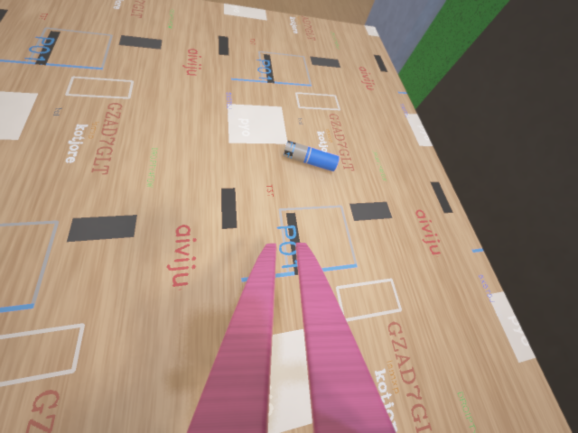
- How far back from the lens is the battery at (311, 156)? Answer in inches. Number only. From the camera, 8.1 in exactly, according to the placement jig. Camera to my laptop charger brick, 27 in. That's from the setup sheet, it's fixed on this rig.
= 8.1
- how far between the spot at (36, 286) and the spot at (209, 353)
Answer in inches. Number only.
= 5
